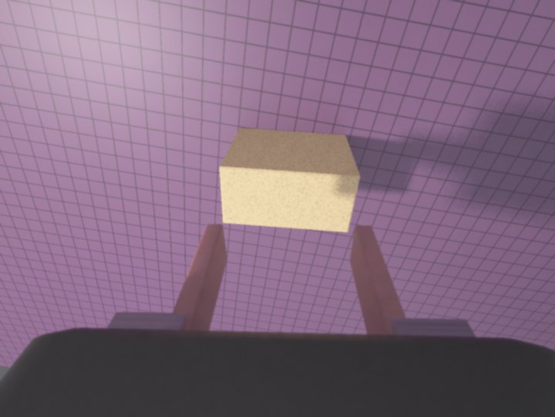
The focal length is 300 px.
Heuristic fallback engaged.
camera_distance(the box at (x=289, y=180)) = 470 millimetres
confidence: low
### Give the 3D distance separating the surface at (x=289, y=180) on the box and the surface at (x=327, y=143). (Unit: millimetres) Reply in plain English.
That's roughly 50 millimetres.

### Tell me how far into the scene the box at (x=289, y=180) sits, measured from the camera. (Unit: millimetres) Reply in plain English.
155 millimetres.

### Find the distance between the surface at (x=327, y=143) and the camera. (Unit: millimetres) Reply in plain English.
Its depth is about 189 millimetres.

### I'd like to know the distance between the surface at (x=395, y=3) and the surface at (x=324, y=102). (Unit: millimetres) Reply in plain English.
Approximately 62 millimetres.

